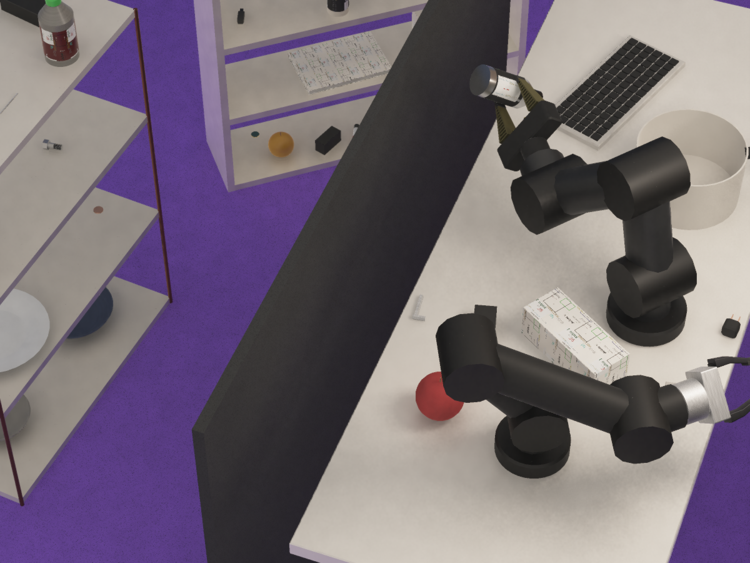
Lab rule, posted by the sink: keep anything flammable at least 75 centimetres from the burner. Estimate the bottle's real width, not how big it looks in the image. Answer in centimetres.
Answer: Something like 6 centimetres.
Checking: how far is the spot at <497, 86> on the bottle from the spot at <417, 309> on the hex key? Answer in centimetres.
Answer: Estimated: 42 centimetres.
